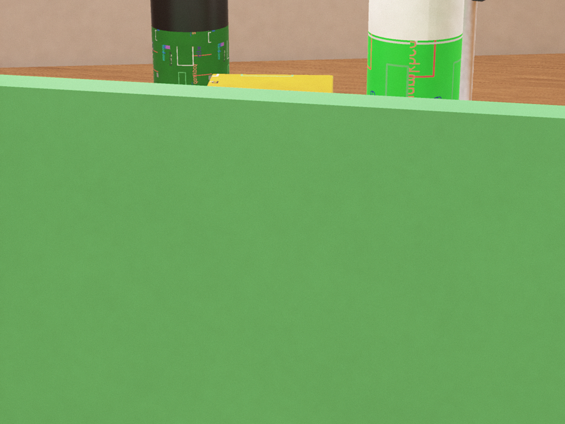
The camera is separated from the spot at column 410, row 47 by 103.1 centimetres.
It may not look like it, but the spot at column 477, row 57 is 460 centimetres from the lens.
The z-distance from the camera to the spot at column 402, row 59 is 104.5 centimetres.
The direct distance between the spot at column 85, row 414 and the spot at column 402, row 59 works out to 57.2 centimetres.
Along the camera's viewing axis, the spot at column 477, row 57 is 460 centimetres out.
